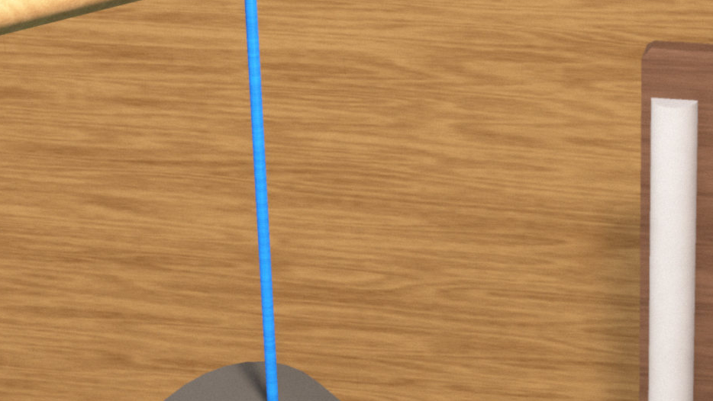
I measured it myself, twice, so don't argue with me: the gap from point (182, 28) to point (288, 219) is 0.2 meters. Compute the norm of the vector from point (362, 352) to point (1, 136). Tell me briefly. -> Measured point to point, point (362, 352) and point (1, 136) are 0.38 meters apart.
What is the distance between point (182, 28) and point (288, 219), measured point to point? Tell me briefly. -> Taking depth into account, point (182, 28) and point (288, 219) are 0.2 meters apart.
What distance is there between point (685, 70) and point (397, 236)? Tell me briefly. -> The distance from point (685, 70) to point (397, 236) is 0.87 meters.
